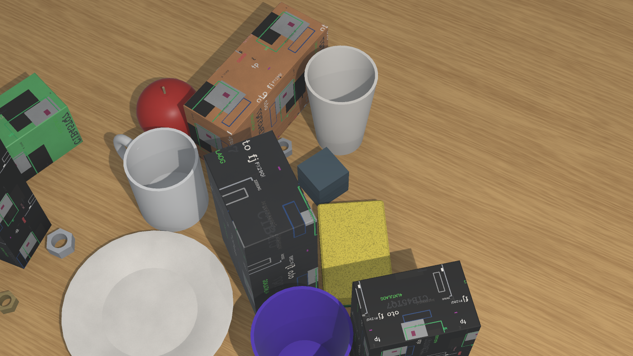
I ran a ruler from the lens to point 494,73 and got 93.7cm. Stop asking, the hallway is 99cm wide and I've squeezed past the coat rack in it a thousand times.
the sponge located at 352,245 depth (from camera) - 80.7cm.
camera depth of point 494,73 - 93.7cm.
